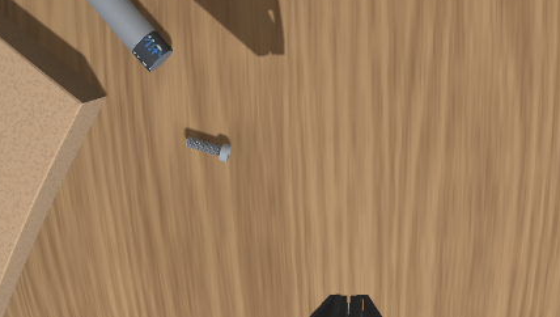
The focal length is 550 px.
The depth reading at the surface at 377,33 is 22.8 centimeters.
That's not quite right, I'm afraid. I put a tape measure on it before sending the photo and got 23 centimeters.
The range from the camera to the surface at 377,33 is 23 centimeters.
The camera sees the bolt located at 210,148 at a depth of 24.6 centimeters.
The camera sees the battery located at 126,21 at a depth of 23 centimeters.
